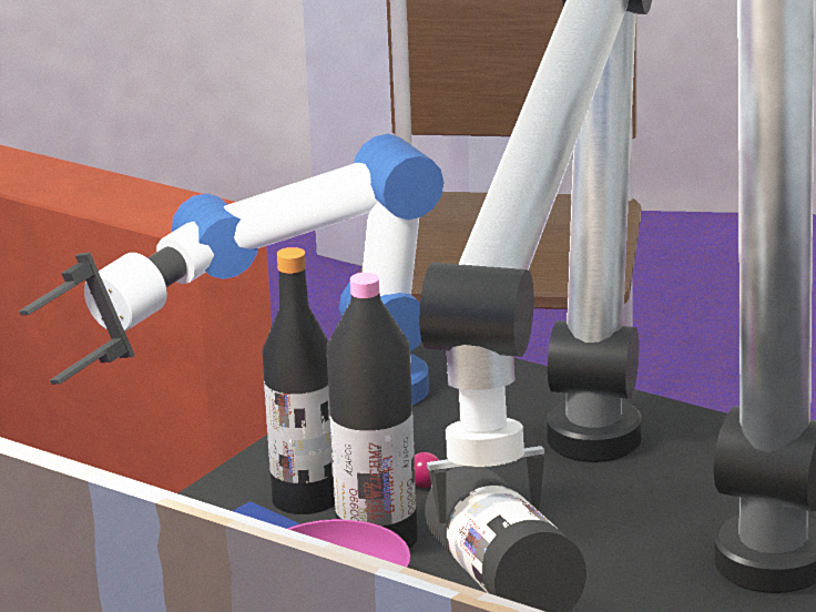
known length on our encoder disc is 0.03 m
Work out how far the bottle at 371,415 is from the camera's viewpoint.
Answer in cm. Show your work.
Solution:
Physical size: about 8.8 cm
Edges: (329, 413), (412, 409)
Size in the image = sqrt((412 - 329)^2 + (413 - 409)^2) = 83 px
Focal length: about 2490 px
Distance = focal length * physical size / size in the image = 2490 * 8.8 / 83 = 264.0 cm
